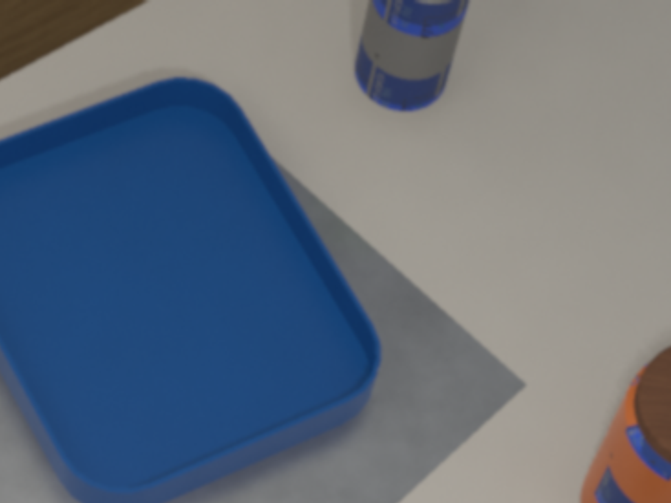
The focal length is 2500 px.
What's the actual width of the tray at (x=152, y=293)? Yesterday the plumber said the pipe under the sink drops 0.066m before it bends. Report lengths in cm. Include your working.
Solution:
Depth ≈ 153.1 cm
Edges: (0, 372), (300, 208)
Span in the image = √((300 − 0)² + (372 − 208)²) = 342 px
True span = depth × span in the image / focal length = 153.1 × 342 / 2500 = 20.9 cm
